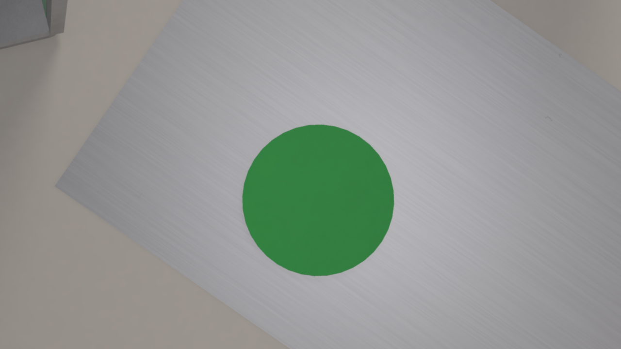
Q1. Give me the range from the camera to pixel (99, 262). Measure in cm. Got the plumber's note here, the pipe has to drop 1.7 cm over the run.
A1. Its depth is about 66 cm.

